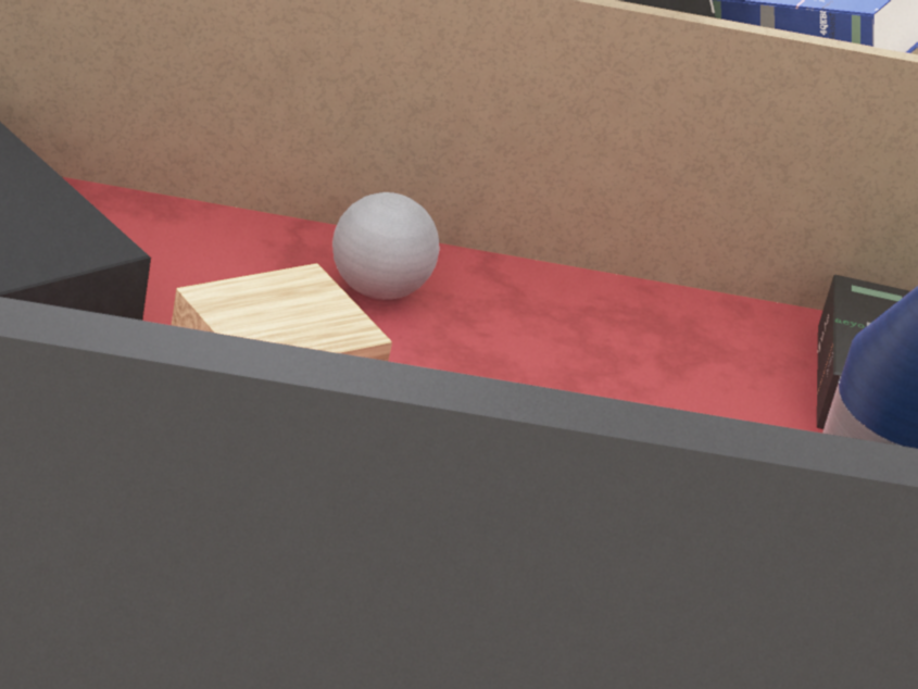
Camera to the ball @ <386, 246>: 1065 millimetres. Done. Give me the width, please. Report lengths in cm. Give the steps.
Distance from the camera ≈ 106.5 cm (your figure)
Opposite edges: (332, 246), (438, 246)
Size in the image = 438 - 332 = 106 px
Focal length ≈ 2620 px
Actual size = distance from the camera * size in the image / focal length = 106.5 * 106 / 2620 = 4.3 cm
